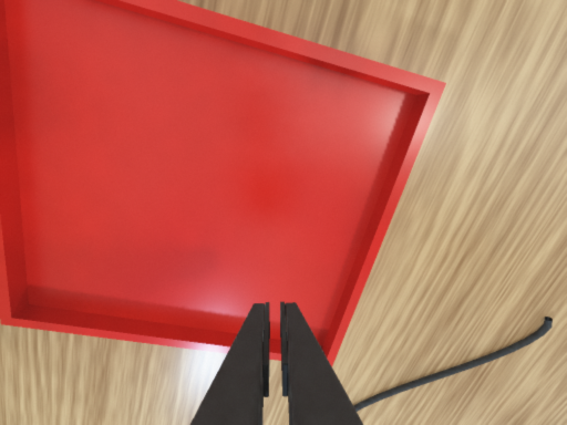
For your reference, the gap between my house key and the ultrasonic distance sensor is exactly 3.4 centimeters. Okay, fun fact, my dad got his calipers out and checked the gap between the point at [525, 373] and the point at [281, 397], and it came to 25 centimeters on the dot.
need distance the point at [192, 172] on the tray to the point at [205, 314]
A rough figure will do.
12 centimeters
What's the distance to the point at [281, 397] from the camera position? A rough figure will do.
26 centimeters
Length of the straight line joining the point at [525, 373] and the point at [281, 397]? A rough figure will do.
25 centimeters
